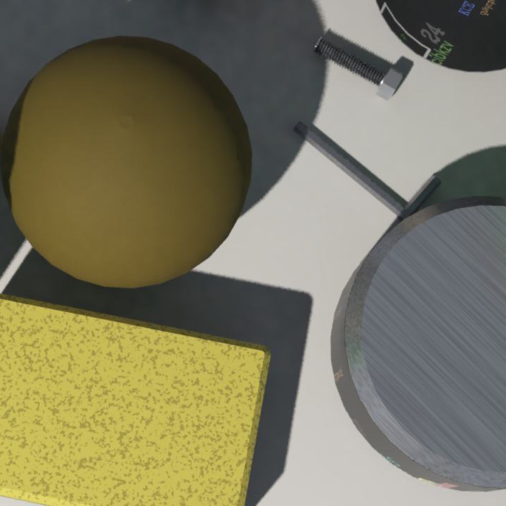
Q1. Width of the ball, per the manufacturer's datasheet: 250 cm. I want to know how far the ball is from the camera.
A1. About 33.3 cm from the camera.

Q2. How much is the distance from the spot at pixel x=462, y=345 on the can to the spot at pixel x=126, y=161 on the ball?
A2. approx 11.1 cm

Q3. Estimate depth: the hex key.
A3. 40.3 cm, roughly.

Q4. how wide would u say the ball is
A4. About 7 cm, going by the photo. Is 250 cm a typo?

